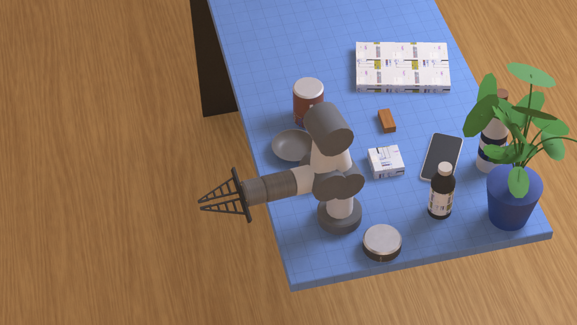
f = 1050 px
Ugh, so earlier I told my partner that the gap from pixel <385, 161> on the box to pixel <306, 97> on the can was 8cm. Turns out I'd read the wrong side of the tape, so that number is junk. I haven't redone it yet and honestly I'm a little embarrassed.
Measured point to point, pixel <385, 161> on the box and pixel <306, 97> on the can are 24cm apart.
